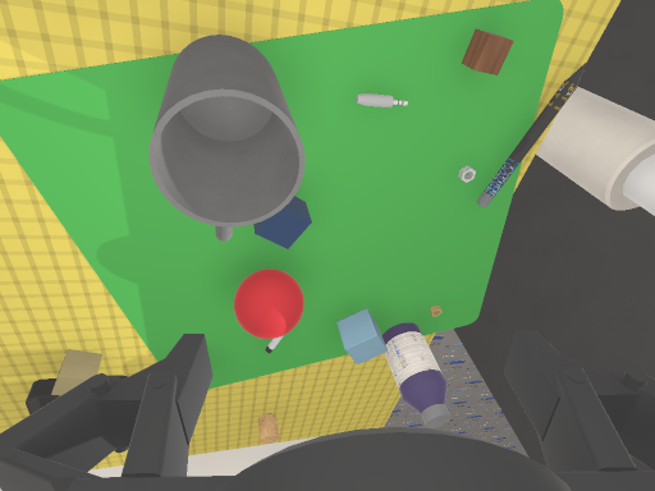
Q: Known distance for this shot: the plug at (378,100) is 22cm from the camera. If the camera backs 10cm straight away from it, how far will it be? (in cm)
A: 32cm
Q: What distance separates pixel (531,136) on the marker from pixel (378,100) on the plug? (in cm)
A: 11.8cm
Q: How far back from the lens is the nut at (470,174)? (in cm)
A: 27.6cm
